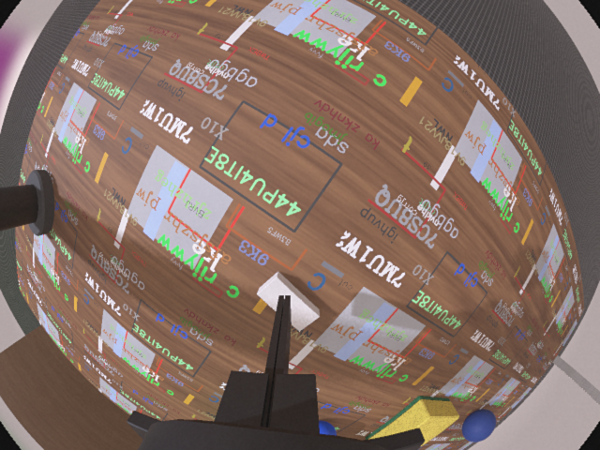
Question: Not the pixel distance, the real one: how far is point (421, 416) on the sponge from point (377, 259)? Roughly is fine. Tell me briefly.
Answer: ~0.22 m

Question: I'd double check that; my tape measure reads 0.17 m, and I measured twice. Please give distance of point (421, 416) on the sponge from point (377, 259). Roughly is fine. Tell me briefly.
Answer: I get 0.17 m.

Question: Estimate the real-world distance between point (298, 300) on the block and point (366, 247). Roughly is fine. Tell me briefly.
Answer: It comes to 0.05 m.

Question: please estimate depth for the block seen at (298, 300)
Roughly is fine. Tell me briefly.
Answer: It's 0.12 m away.

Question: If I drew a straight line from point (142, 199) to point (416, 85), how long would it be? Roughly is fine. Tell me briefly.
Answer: I get 0.19 m.

